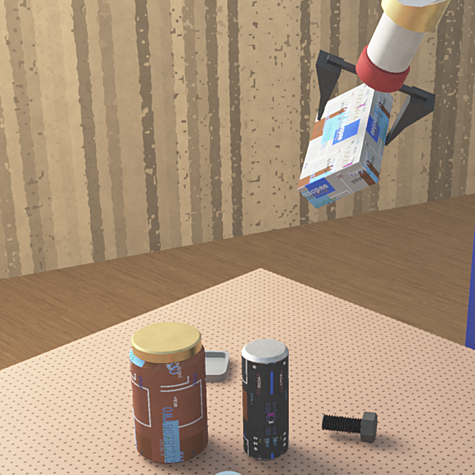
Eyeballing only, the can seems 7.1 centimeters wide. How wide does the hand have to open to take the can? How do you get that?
Distance ≈ 106.3 cm
Edge pixels: (242, 399), (288, 399)
Apparent size = 288 - 242 = 46 px
Focal length ≈ 950 px
Real size = distance * apparent size / focal length = 106.3 * 46 / 950 = 5.1 cm
